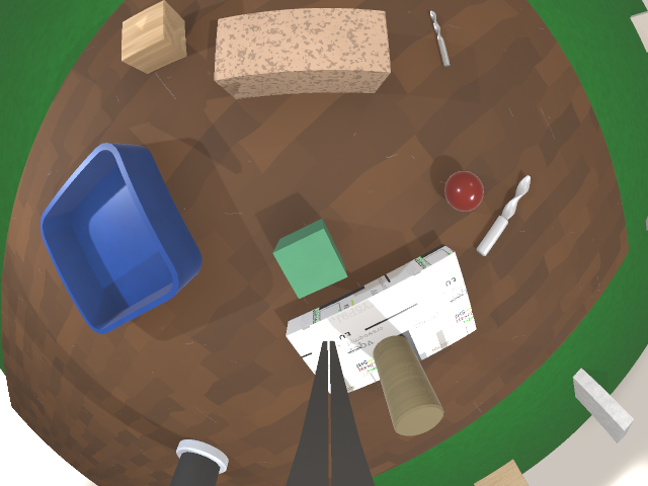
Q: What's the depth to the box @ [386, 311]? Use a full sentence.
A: The distance between the lens and the box @ [386, 311] is 223 mm.
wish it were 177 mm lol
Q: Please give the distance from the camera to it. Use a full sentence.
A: The distance from the camera to the box @ [386, 311] is 223 mm.
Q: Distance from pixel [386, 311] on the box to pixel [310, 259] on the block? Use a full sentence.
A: In the real scene, pixel [310, 259] on the block and pixel [386, 311] on the box are separated by 85 mm, point to point.
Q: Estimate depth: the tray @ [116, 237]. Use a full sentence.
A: The depth at the tray @ [116, 237] is 222 mm.
